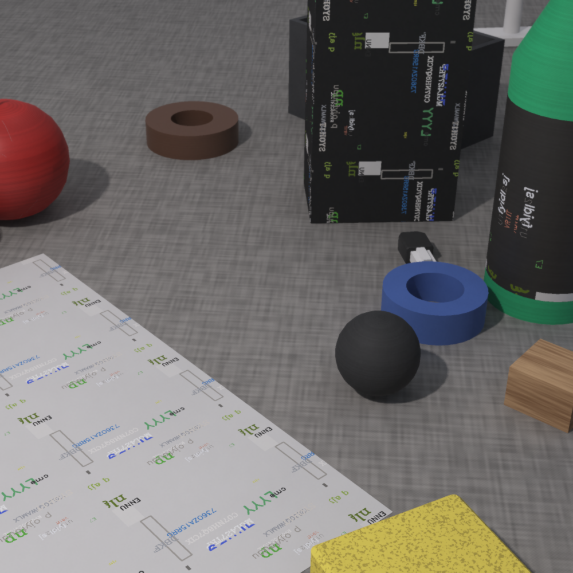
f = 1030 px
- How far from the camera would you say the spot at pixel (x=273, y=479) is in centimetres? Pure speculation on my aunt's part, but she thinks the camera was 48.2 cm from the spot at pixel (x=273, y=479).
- 46 cm.
